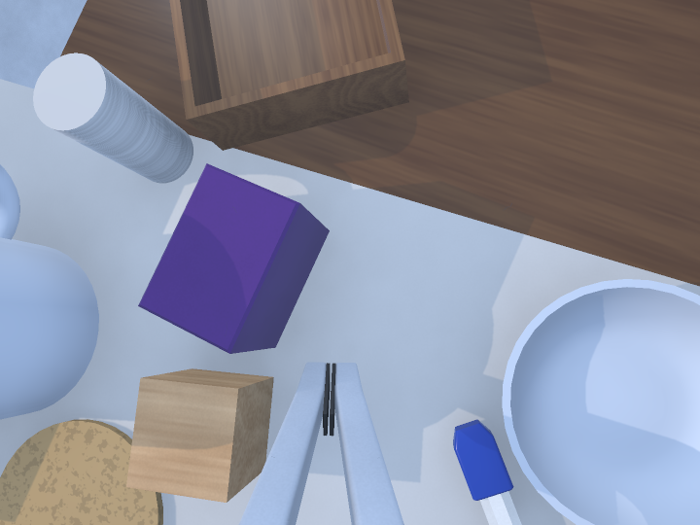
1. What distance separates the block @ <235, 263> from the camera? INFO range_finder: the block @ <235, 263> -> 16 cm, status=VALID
16 cm
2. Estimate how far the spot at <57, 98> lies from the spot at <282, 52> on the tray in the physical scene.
Roughly 9.9 cm
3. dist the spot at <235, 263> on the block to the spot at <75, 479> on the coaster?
Roughly 13.6 cm
